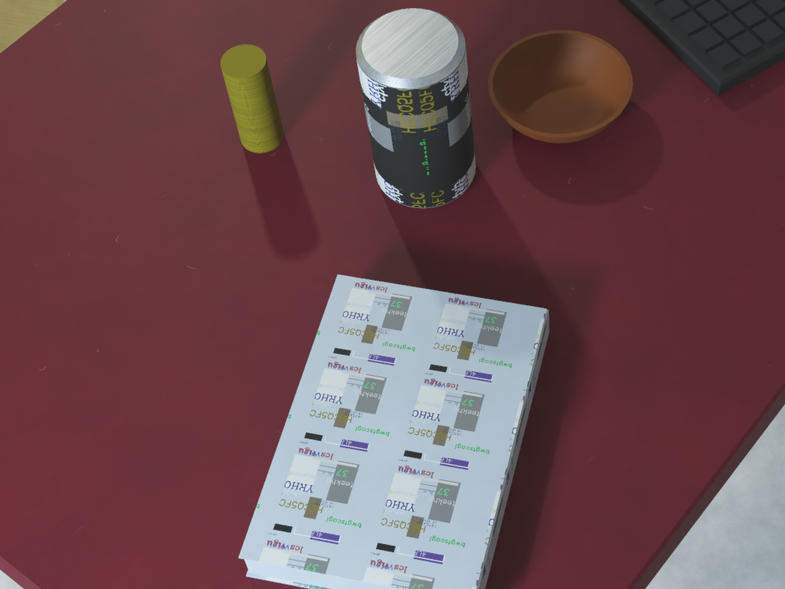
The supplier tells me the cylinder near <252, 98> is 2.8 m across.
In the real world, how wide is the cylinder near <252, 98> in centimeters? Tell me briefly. That 2.8 m doesn't fit this picture. I'd estimate 2.8 centimeters.
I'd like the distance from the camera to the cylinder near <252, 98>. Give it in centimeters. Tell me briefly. It's 100.1 centimeters away.
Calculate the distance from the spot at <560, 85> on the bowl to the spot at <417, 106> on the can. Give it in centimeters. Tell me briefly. About 16.7 centimeters, straight-line.
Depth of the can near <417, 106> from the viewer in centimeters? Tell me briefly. 92.8 centimeters, roughly.
